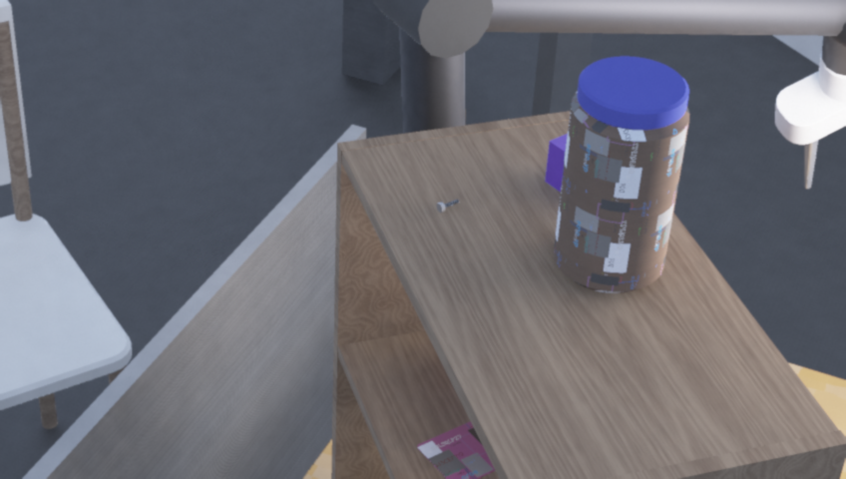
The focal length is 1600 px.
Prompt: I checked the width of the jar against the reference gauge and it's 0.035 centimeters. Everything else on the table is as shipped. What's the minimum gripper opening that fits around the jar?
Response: That 0.035 centimeters doesn't fit this picture. I'd estimate 7.5 centimeters.

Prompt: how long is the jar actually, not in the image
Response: Approximately 15.8 centimeters

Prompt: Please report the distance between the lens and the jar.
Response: Approximately 101.9 centimeters

